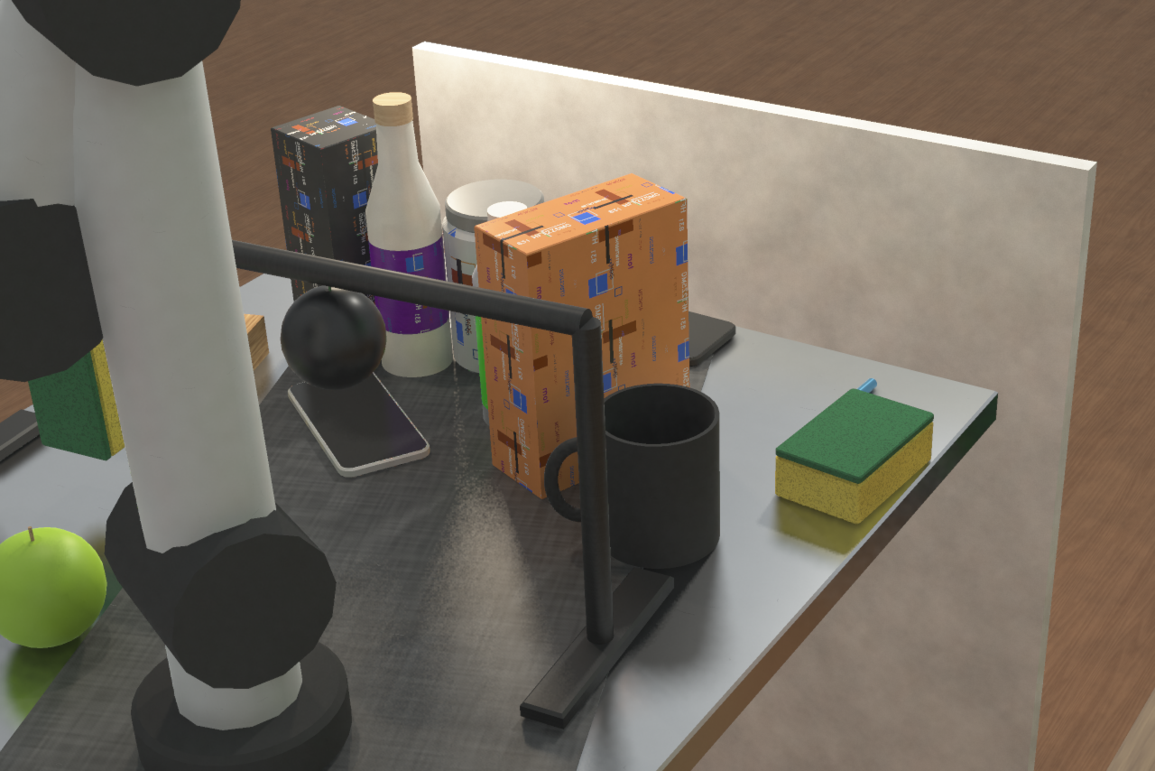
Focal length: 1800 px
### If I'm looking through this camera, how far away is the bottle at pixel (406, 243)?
4.7 feet

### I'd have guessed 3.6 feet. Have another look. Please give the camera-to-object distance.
4.7 feet

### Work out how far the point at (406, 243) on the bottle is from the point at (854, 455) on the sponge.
1.3 feet

